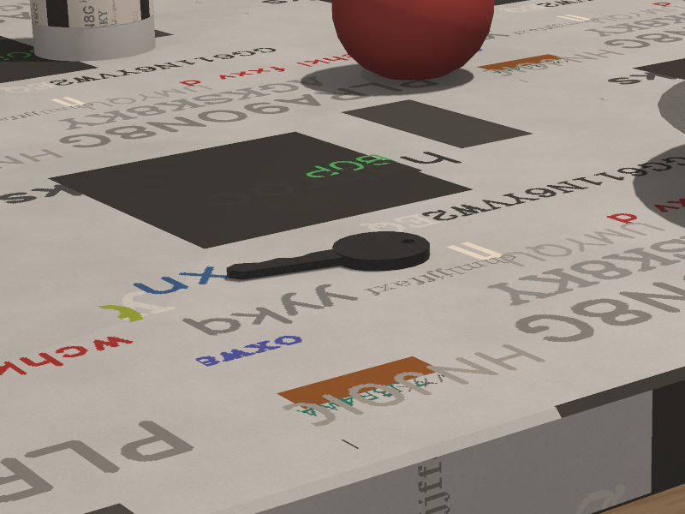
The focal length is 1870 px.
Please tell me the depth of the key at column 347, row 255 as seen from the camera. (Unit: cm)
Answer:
Approximately 52.5 centimeters.
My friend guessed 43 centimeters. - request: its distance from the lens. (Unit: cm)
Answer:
About 52.5 centimeters.
